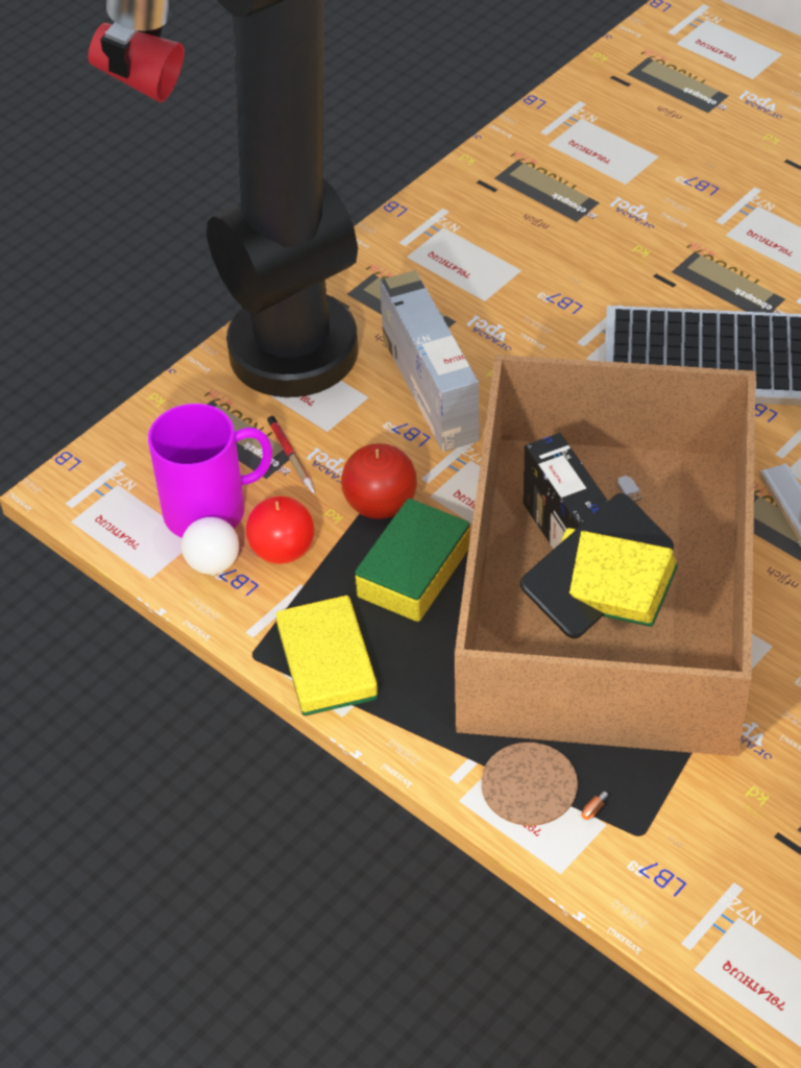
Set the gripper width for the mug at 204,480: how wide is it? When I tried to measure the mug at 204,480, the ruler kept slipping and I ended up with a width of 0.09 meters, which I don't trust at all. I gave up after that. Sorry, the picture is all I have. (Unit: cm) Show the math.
Distance from the camera ~ 196.0 cm
Endpoints: (154, 476), (271, 455)
Apparent size = sqrt((271 - 154)**2 + (476 - 455)**2) = 119 px
Focal length ~ 1960 px
Actual size = distance from the camera * apparent size / focal length = 196.0 * 119 / 1960 = 11.9 cm
